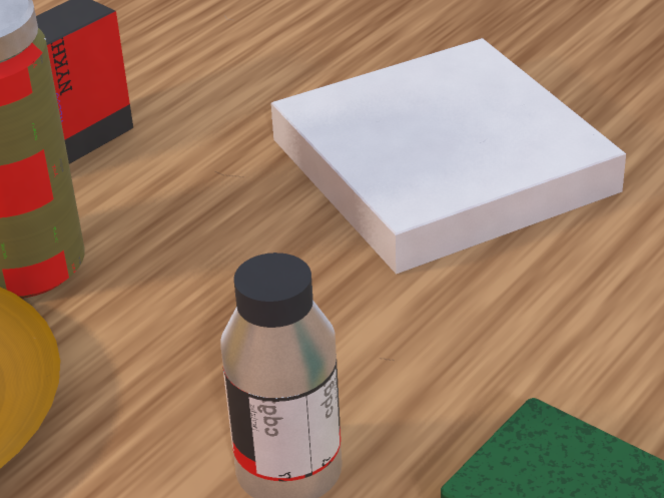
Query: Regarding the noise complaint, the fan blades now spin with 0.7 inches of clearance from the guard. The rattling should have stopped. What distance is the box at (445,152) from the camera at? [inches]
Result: 30.1
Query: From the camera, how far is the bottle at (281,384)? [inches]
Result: 22.2
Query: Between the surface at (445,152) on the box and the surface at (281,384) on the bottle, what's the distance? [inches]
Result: 9.4
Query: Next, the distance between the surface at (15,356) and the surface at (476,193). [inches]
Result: 9.4
